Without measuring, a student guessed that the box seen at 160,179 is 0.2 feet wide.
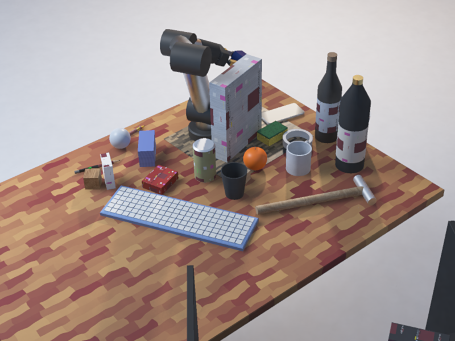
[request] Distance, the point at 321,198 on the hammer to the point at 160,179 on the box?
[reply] approximately 1.6 feet
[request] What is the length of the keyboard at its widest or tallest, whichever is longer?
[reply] approximately 1.4 feet
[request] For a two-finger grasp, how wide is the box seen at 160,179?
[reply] approximately 0.3 feet
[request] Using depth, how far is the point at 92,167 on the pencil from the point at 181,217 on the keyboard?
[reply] approximately 1.2 feet
